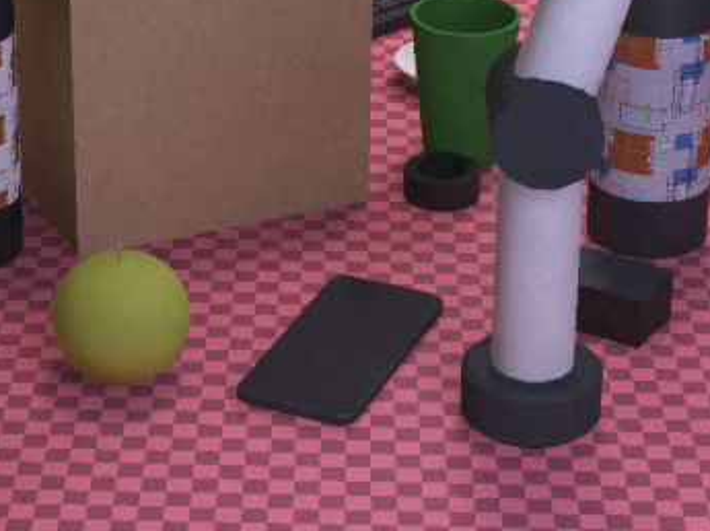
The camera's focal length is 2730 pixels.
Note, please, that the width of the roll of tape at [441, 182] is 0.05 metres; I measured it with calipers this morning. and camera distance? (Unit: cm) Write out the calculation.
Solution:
True size ~ 5.0 cm, as given
Opposite edges: (404, 182), (478, 182)
Size in the image = 478 - 404 = 74 px
Depth = focal length * true size / size in the image = 2730 * 5.0 / 74 = 184.5 cm
